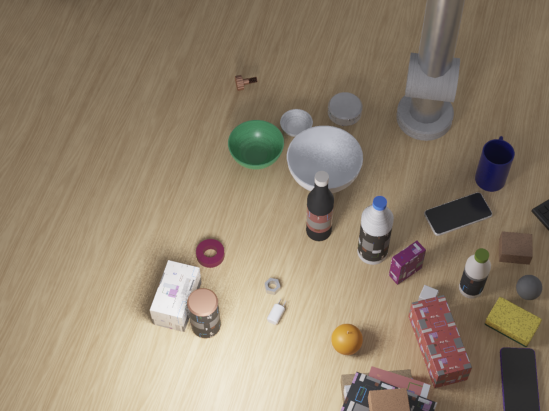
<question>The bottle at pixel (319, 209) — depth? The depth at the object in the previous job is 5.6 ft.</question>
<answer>7.5 ft, roughly.</answer>
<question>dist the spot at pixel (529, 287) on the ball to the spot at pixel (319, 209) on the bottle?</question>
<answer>Around 1.6 ft.</answer>
